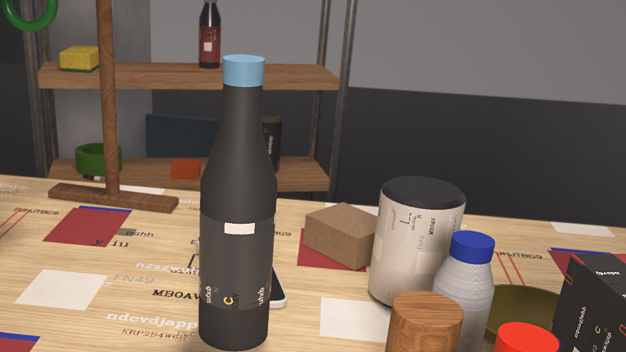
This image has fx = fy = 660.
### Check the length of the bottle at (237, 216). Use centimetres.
23.4 centimetres

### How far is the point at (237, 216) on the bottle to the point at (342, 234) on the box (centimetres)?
21.7 centimetres

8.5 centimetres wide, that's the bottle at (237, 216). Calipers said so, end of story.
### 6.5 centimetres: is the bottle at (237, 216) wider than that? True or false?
True

